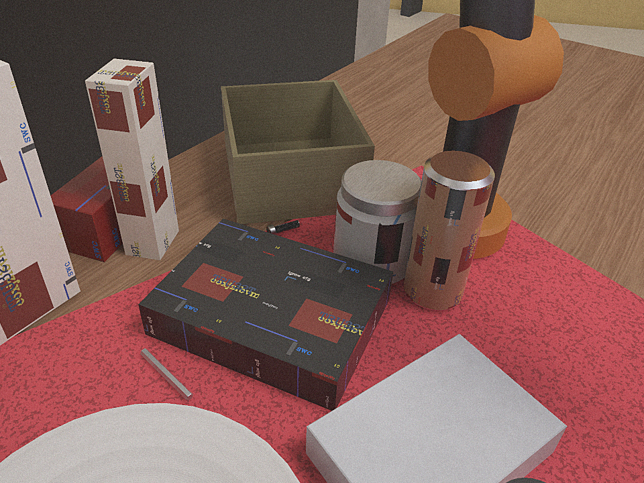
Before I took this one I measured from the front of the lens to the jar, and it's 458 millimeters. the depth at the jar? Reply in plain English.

The distance from the camera to the jar is 458 millimeters.

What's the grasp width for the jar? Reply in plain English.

In reality, the jar is 66 millimeters wide.

